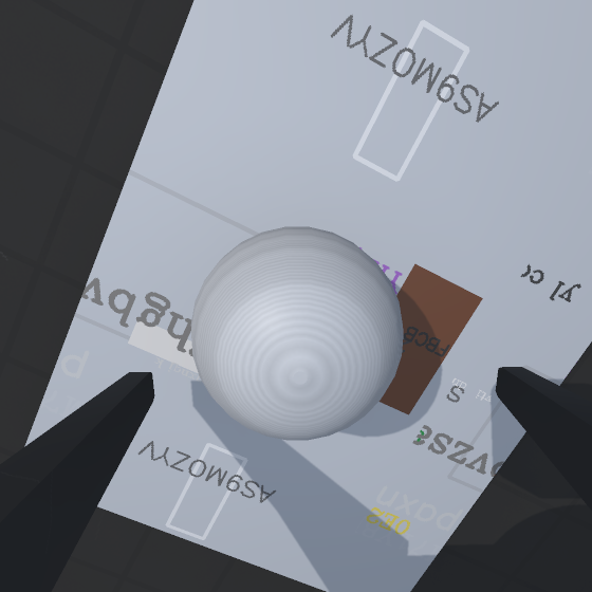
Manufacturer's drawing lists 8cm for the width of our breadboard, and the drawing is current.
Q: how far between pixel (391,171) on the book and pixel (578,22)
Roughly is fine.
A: approx 7cm
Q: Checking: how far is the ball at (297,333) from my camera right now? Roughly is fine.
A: About 8cm.
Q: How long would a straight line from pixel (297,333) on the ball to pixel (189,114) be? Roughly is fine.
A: They're about 8cm apart.
